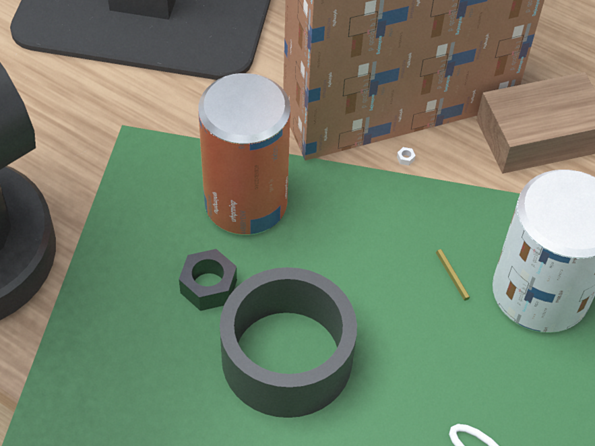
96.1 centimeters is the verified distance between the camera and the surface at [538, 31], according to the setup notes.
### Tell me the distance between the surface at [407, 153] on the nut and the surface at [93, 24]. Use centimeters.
28.6 centimeters

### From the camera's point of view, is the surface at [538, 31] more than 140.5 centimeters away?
no

